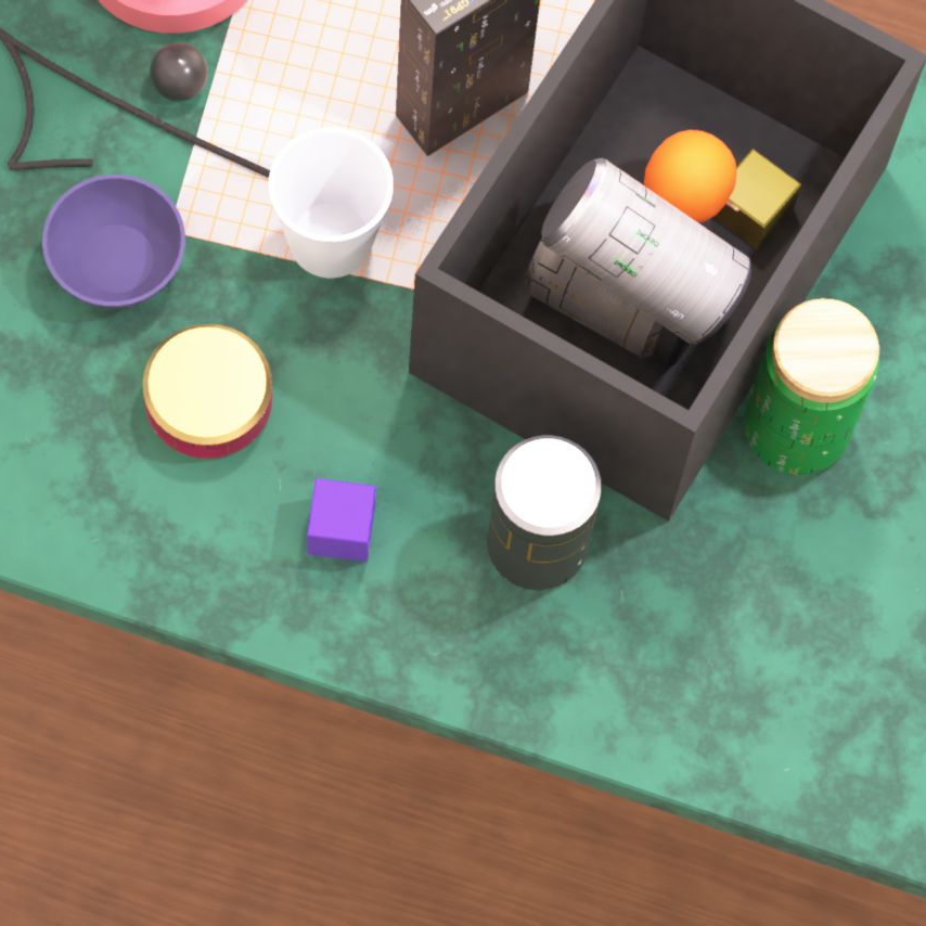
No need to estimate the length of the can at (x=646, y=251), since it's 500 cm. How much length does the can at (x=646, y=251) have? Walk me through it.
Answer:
500 cm can't be right, so I'll go by the picture.
Depth ≈ 215.2 cm
Edges: (561, 193), (733, 310)
Size in pixels = √((733 − 561)² + (310 − 193)²) = 208 px
Focal length ≈ 3430 px
Actual size = depth × size in pixels / focal length = 215.2 × 208 / 3430 = 13.1 cm
